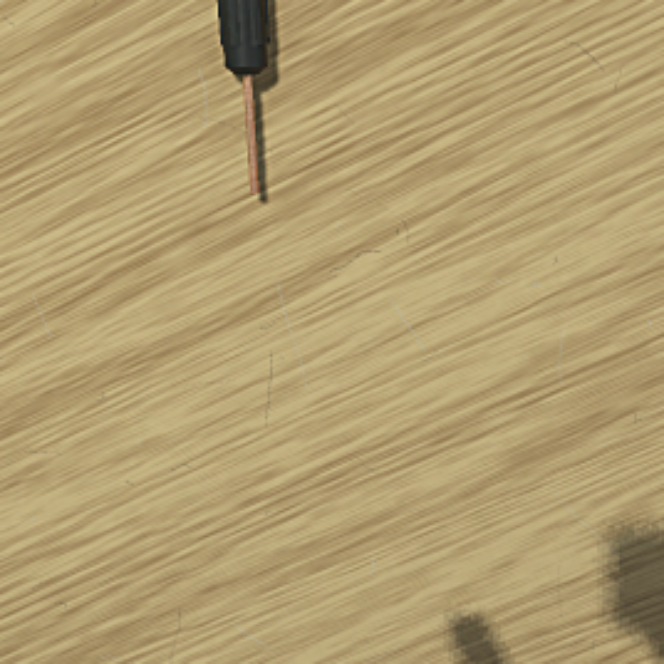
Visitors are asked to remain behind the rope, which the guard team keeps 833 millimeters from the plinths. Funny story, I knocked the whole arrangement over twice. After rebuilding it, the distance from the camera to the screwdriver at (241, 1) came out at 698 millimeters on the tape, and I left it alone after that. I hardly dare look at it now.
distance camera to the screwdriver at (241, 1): 698 millimeters.
